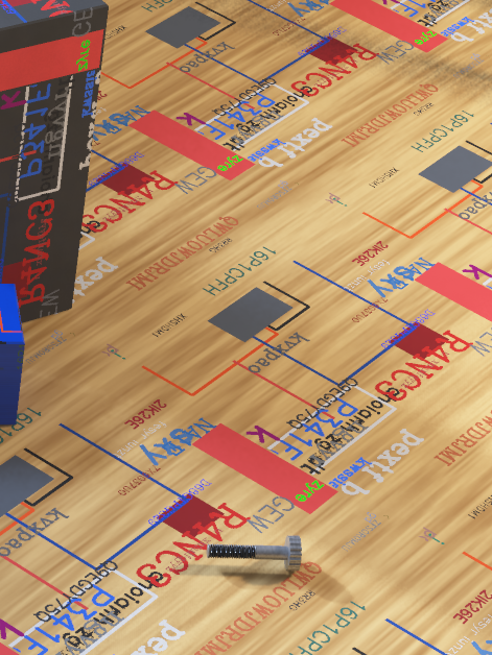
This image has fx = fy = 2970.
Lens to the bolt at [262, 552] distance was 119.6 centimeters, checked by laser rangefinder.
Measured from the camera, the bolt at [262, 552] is 119.6 centimeters away.
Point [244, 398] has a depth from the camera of 128.8 centimeters.
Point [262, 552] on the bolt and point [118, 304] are 18 centimeters apart.
